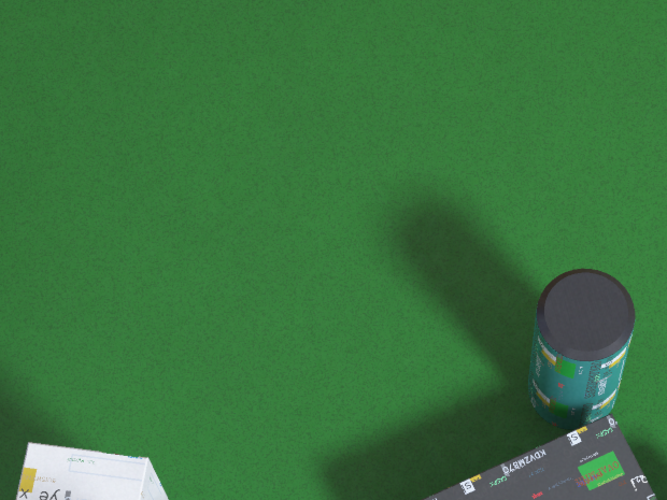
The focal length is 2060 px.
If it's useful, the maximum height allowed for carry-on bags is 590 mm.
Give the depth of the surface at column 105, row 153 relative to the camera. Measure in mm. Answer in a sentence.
Seen from the camera, the surface at column 105, row 153 lies at a depth of 1293 mm.

